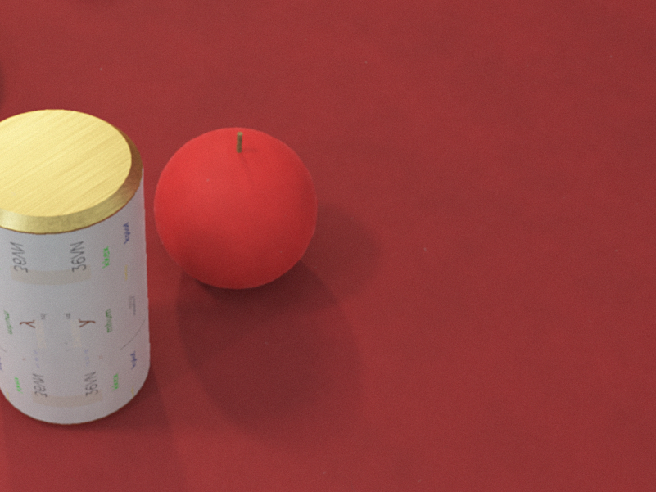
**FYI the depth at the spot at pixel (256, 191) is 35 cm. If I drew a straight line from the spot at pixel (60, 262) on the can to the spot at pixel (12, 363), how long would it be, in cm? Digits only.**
5.2

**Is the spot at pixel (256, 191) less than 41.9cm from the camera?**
yes

